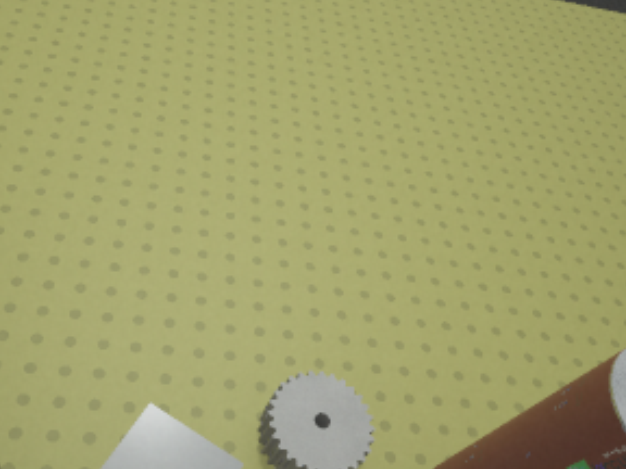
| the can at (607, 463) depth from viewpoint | 177 millimetres |
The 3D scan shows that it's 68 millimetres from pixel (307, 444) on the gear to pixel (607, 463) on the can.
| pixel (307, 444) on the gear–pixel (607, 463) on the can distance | 68 millimetres |
